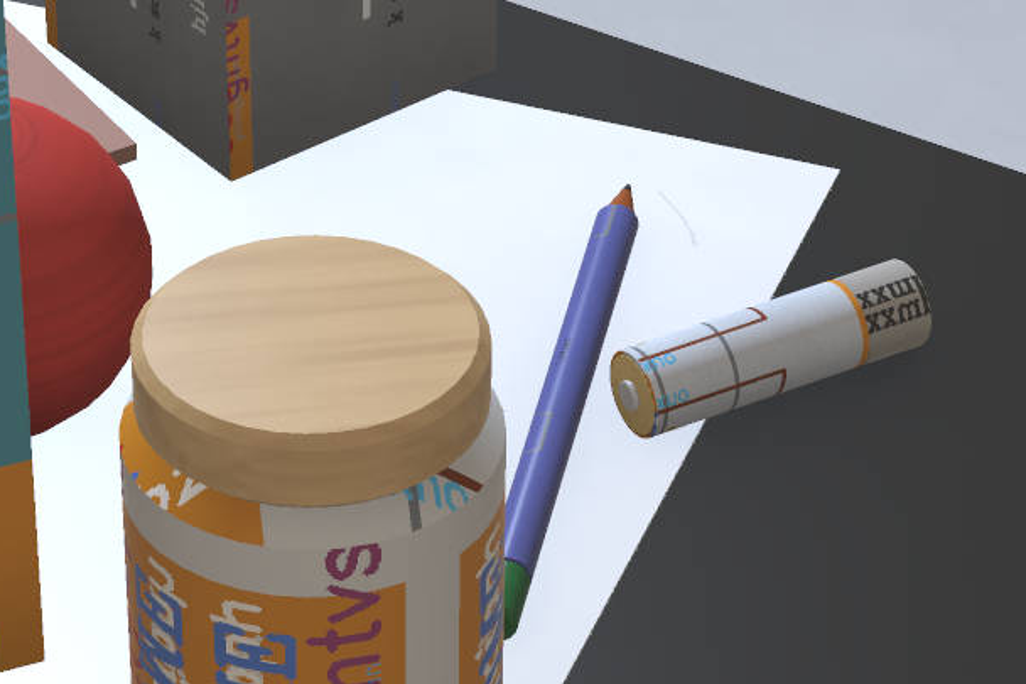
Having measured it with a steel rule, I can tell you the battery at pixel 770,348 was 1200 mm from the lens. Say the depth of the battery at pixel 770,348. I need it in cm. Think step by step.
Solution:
Distance from the camera ≈ 120.0 cm (given)
So the depth is 120.0 cm.
